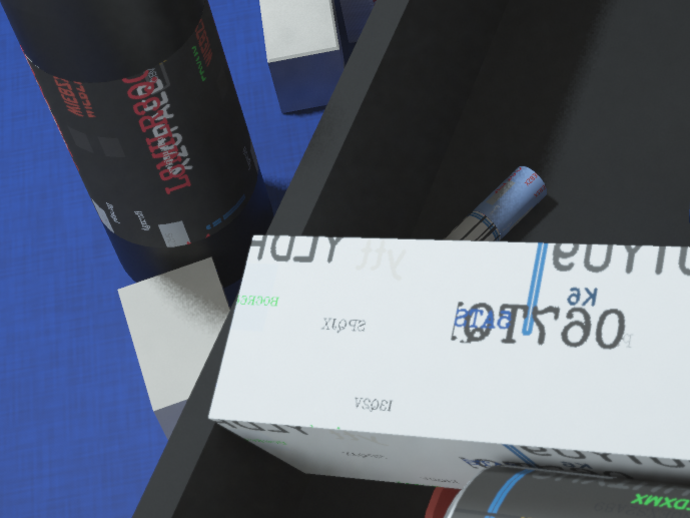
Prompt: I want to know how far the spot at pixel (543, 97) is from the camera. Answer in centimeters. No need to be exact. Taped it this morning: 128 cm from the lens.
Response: 128

